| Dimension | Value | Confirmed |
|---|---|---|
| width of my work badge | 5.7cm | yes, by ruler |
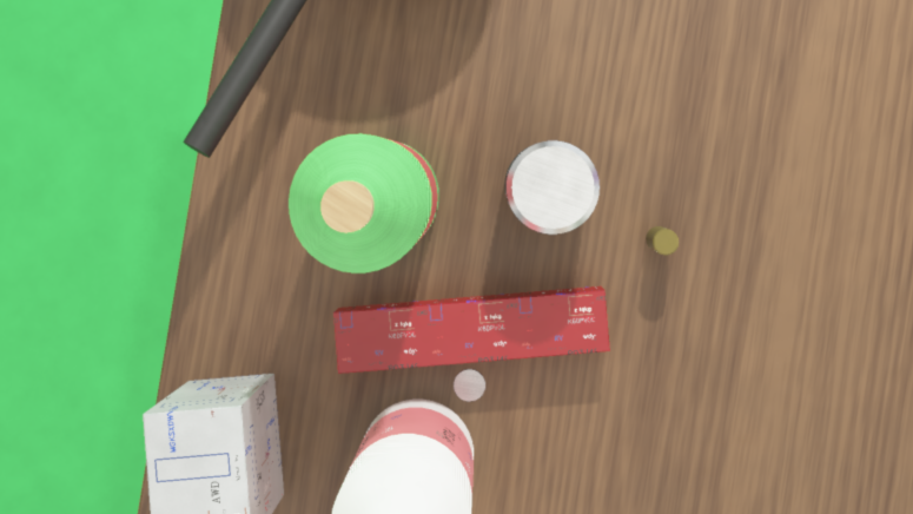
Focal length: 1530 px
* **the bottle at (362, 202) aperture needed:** 9.1cm
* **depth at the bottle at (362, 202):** 89.2cm
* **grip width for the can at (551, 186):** 6.6cm
